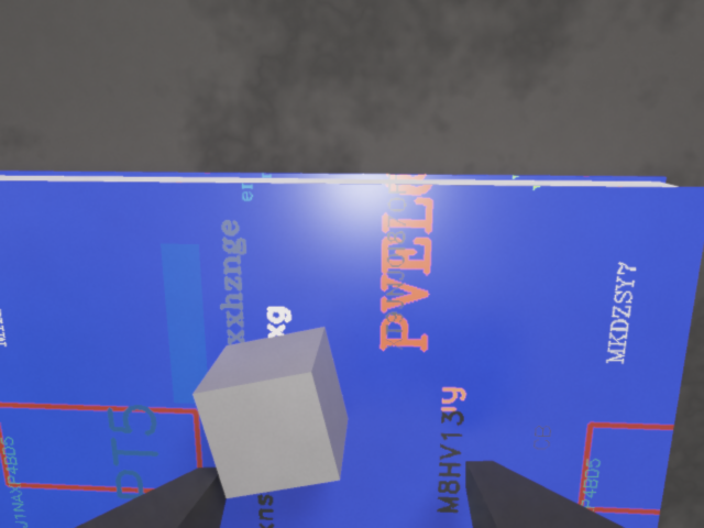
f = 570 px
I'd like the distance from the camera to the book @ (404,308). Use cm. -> 16.7 cm
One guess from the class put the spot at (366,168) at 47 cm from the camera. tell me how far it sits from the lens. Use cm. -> 18.4 cm
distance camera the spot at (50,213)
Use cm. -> 16.6 cm
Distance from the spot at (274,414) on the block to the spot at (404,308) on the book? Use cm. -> 4.9 cm
